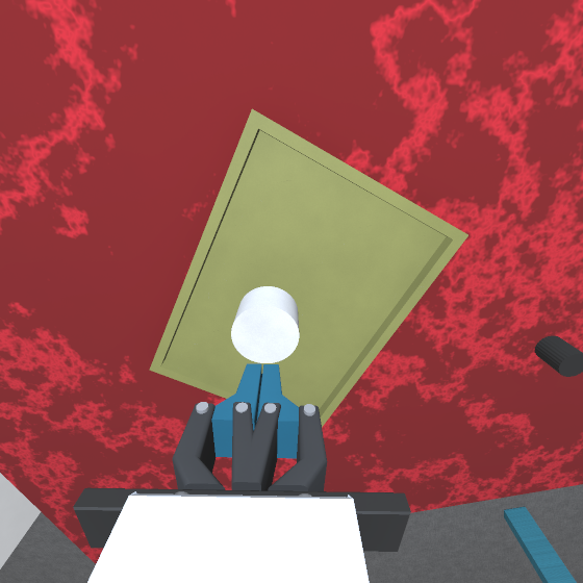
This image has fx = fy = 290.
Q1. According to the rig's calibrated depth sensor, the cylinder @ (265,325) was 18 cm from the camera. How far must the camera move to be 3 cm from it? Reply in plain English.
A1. That would be 15 cm.

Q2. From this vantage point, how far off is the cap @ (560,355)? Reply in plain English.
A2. In camera coordinates, the cap @ (560,355) has a depth of 20.7 cm.

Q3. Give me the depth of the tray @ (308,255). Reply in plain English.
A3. The distance from the camera to the tray @ (308,255) is 19.3 cm.

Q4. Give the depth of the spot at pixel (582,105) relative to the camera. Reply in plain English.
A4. The camera sees the spot at pixel (582,105) at a depth of 16.1 cm.

